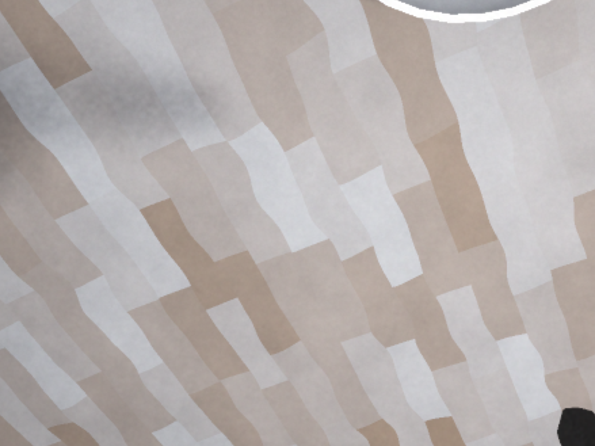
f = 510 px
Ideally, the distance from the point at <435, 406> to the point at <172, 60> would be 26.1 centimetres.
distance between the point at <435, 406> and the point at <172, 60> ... 31.8 centimetres
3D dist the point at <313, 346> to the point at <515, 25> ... 25 centimetres
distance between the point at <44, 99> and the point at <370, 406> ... 31.7 centimetres
